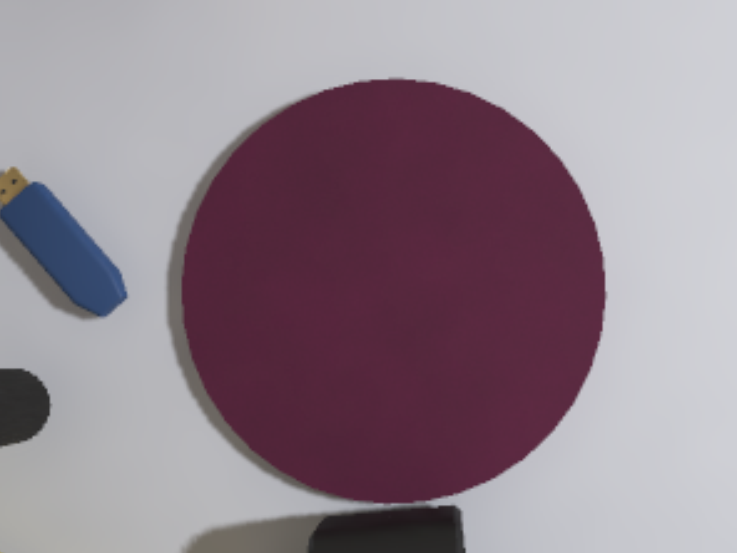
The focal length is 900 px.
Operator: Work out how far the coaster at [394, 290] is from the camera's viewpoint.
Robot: 215 millimeters
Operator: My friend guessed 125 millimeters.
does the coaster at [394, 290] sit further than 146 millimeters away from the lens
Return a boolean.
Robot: true
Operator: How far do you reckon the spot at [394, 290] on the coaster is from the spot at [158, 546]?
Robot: 85 millimeters
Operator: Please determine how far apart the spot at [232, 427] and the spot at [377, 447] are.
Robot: 35 millimeters
